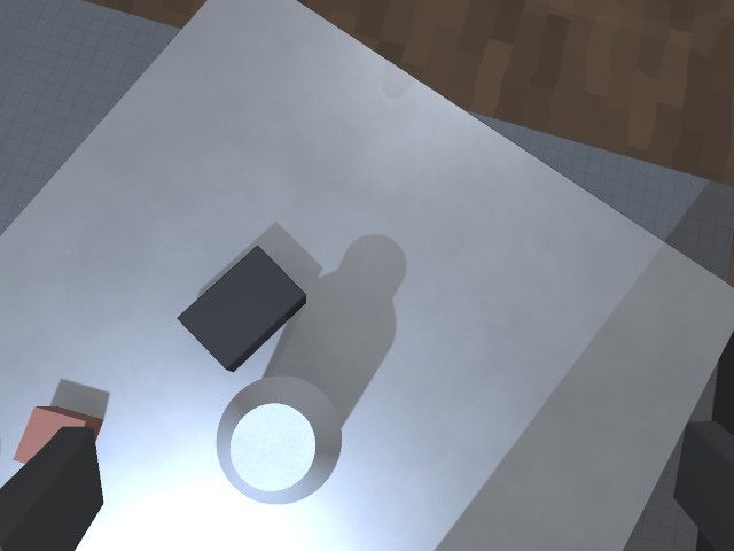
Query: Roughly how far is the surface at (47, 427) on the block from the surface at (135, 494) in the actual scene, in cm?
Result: They're about 6.2 cm apart.
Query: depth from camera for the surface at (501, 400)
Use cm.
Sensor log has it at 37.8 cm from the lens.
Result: The depth is 37.8 cm.
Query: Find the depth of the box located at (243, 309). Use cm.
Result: The camera is 34 cm from the box located at (243, 309).
